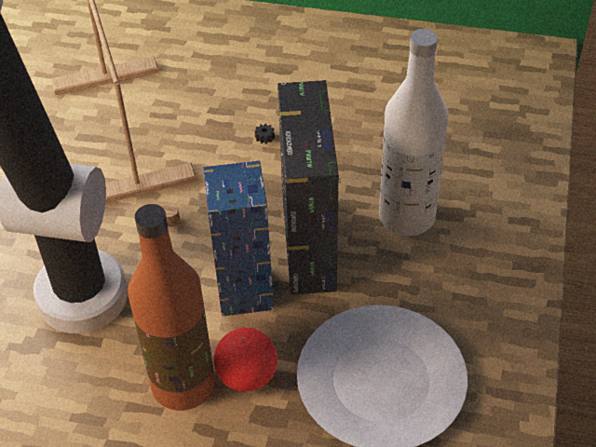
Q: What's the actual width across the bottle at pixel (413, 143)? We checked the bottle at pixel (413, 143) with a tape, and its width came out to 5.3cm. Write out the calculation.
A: True span = 5.3 cm (from the question)
No estimate is needed, so the answer is 5.3 cm.
